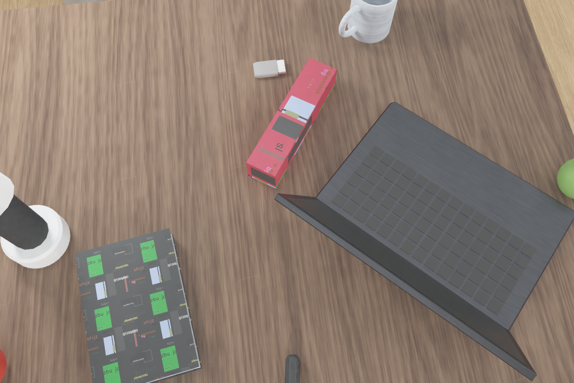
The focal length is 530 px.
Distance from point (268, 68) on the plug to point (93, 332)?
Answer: approx 46 cm
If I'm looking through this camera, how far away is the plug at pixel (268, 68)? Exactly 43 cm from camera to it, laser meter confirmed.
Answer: 43 cm, as you mentioned.
